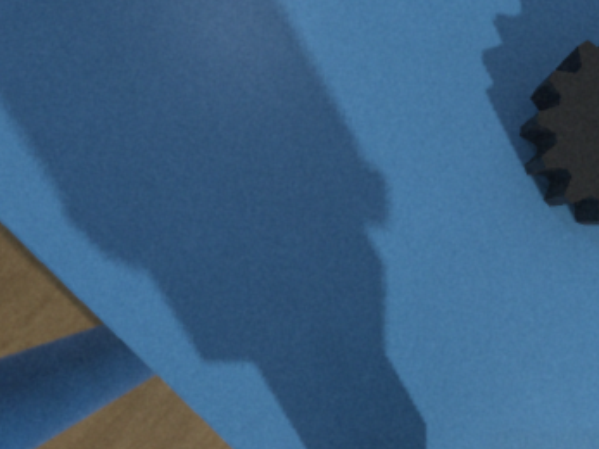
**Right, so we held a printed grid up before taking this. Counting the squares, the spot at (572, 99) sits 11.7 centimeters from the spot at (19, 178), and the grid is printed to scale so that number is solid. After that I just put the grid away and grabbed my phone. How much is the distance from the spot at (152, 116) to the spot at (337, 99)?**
4 centimeters.

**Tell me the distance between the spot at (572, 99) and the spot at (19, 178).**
11.7 centimeters.

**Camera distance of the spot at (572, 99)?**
9.4 centimeters.

